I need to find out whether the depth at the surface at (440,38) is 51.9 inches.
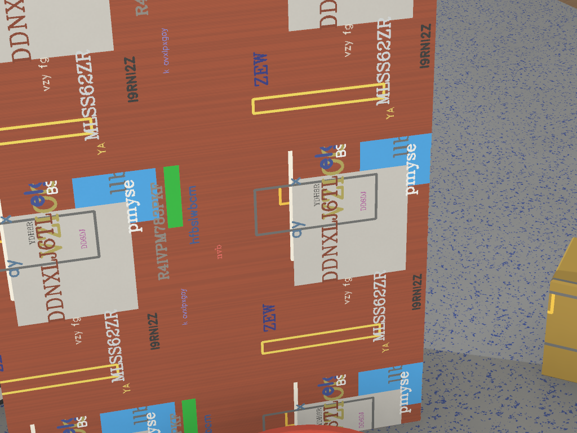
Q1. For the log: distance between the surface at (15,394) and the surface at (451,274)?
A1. 9 inches

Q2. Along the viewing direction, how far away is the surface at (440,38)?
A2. 33.7 inches

